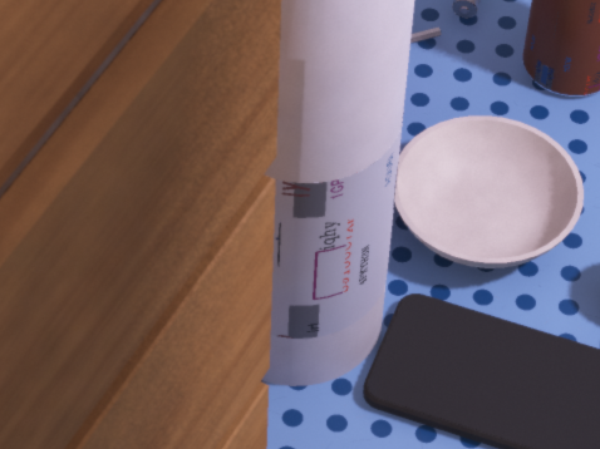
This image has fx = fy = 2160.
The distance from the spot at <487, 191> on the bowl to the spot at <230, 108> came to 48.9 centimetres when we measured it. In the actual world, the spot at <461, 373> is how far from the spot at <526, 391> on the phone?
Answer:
approx. 3.1 centimetres
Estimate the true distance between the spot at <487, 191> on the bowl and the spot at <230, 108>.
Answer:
48.9 centimetres
